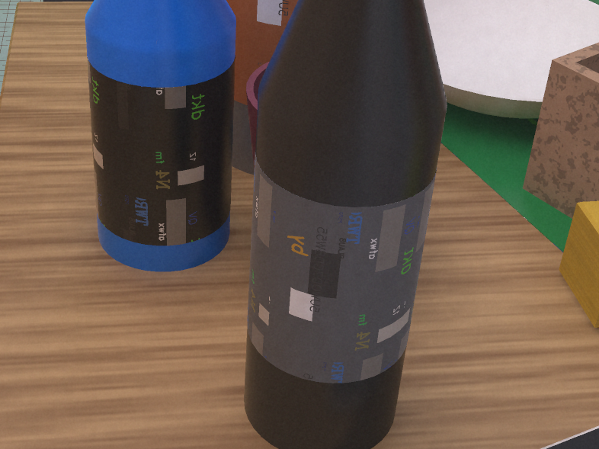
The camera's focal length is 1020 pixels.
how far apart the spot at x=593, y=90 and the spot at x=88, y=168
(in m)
It comes to 0.255 metres.
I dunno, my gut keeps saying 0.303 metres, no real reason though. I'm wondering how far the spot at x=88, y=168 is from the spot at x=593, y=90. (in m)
Around 0.255 metres.
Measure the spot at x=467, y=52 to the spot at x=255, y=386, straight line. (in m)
~0.352 metres
